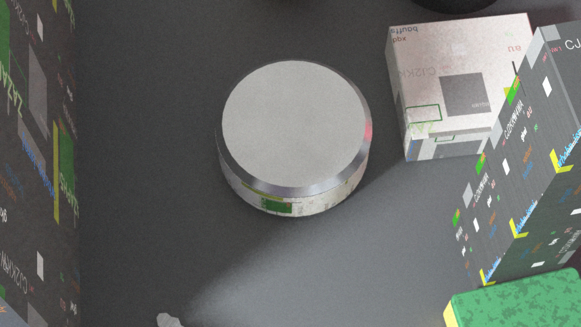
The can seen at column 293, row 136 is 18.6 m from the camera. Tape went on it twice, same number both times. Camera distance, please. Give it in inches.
18.6 m can't be right. It looks like about 18.6 inches.
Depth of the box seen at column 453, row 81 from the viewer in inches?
I'd say 19.5 inches.
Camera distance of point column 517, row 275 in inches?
Somewhere near 17.5 inches.
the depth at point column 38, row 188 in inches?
Depth: 15.9 inches.
